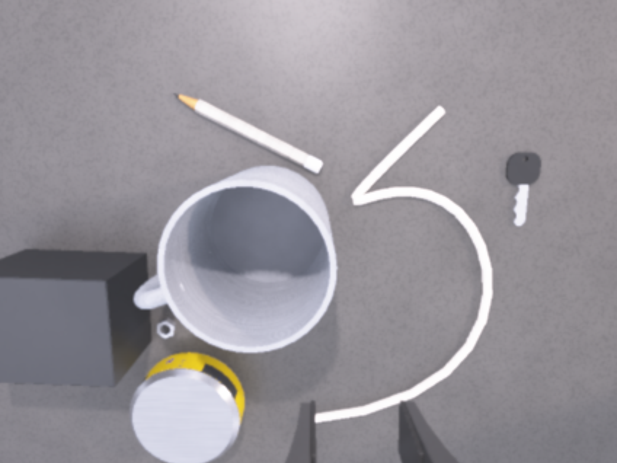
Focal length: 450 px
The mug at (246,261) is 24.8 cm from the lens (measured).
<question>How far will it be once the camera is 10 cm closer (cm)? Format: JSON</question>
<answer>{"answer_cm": 14.8}</answer>
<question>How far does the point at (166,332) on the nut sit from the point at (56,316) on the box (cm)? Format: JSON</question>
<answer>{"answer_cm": 6.7}</answer>
